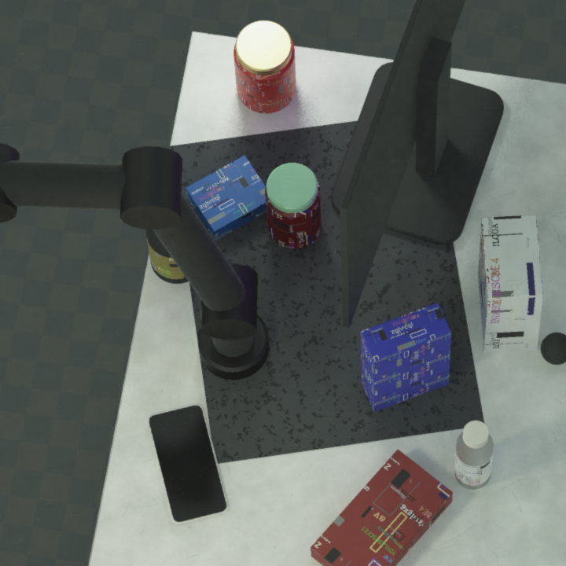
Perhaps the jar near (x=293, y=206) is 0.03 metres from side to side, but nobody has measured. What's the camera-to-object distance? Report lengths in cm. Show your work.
Physical size ≈ 6.5 cm
Edges: (266, 207), (320, 204)
Apparent size = √((320 - 266)² + (207 - 204)²) = 54 px
Focal length ≈ 3580 px
Distance from the camera = focal length · physical size / apparent size = 3580 · 6.5 / 54 = 430.9 cm
